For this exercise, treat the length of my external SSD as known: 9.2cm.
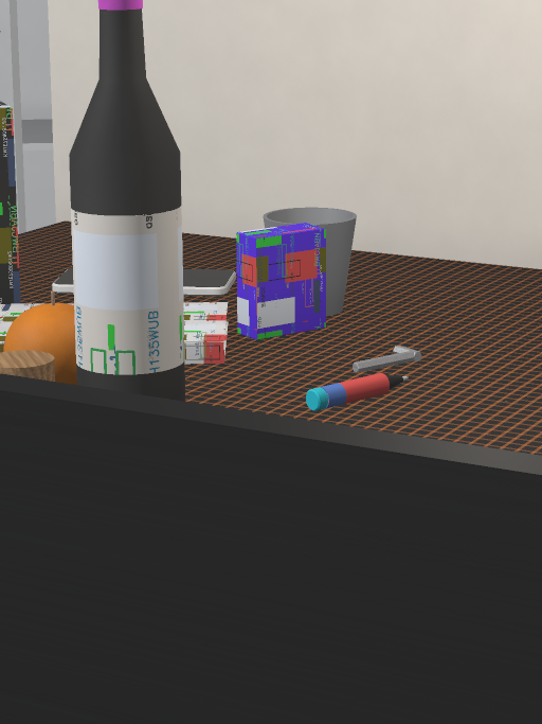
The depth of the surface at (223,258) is 186cm.
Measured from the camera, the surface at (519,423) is 131cm away.
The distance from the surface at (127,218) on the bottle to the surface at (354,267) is 57cm.
